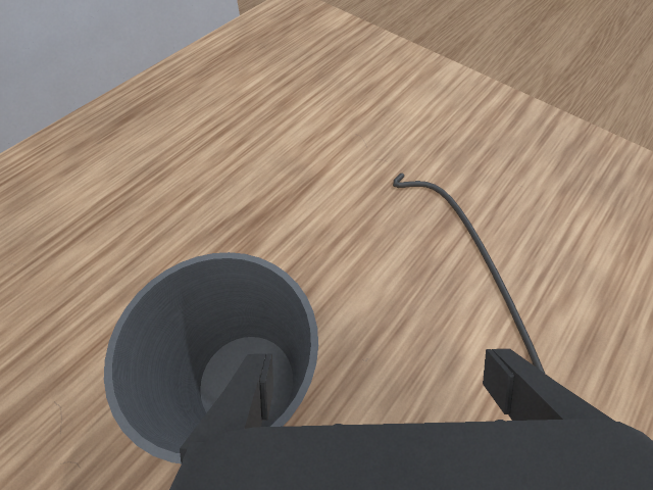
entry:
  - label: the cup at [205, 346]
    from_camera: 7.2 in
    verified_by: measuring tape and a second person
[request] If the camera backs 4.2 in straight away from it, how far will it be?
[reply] That comes to 11.4 in.
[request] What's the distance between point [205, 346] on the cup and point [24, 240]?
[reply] It comes to 5.6 in.
